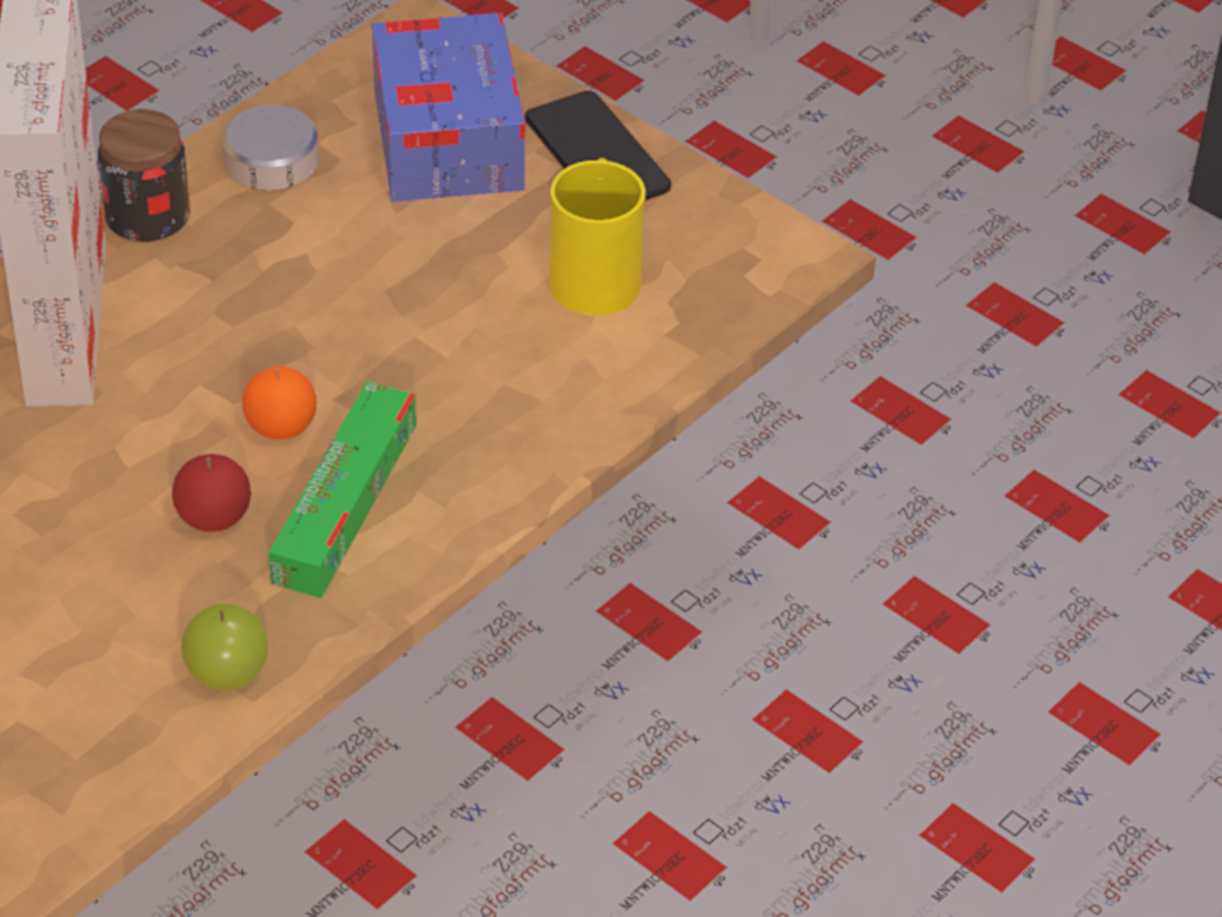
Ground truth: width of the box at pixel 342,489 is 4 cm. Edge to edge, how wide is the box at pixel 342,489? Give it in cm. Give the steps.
True size ≈ 4.0 cm (your figure)
No estimate is needed, so the answer is 4.0 cm.
